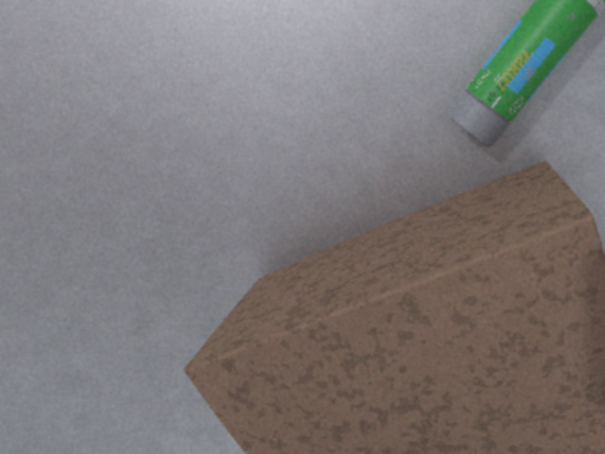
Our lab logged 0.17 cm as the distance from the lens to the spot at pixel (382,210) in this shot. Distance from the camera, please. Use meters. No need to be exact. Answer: That 0.17 cm doesn't fit this picture. I'd estimate 0.17 m.
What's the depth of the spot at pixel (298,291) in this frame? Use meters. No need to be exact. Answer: I'd estimate 0.15 m.
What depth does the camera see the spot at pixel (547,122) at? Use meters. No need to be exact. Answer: Close to 0.15 m.
